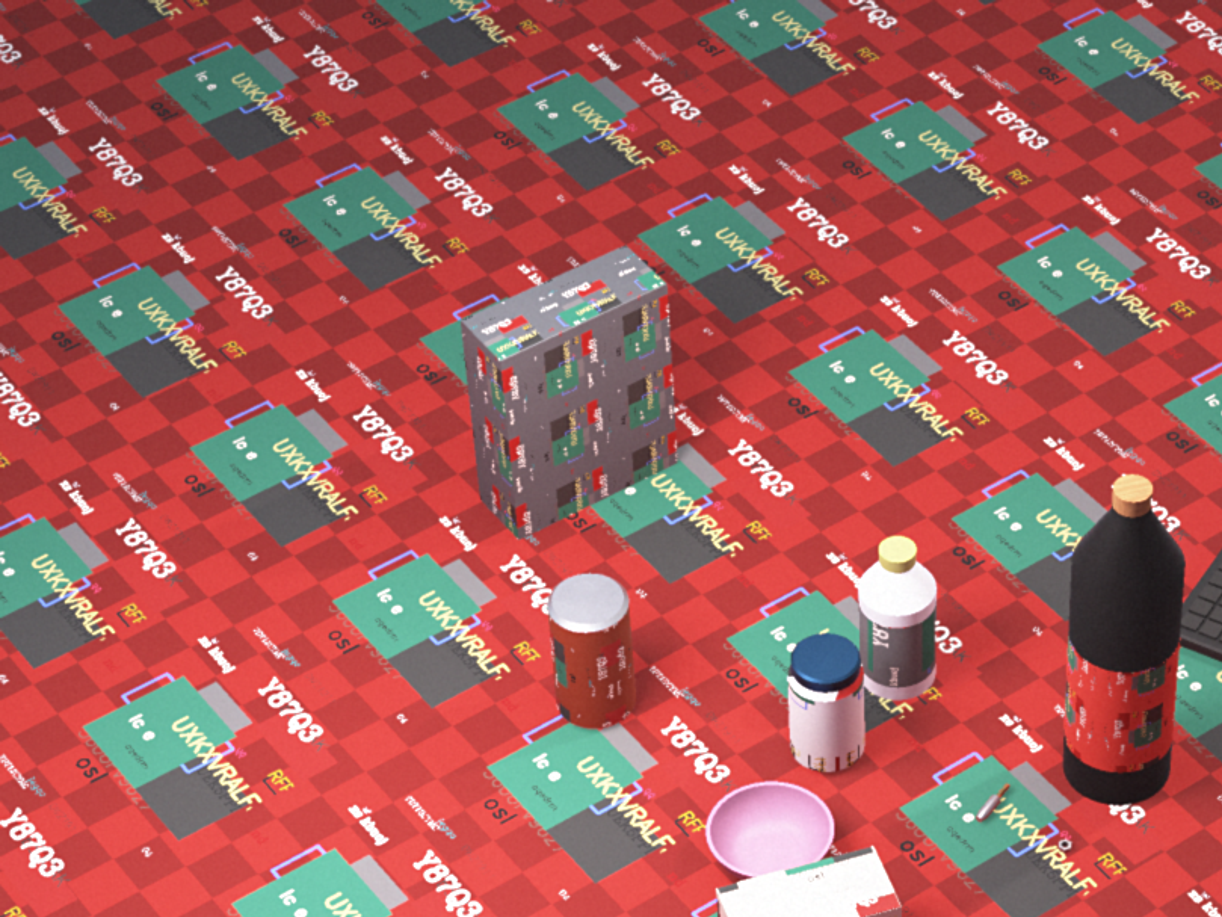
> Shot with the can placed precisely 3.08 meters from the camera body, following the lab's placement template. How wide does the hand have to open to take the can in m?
0.06 meters
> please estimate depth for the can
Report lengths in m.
3.08 meters
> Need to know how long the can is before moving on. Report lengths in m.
0.13 meters
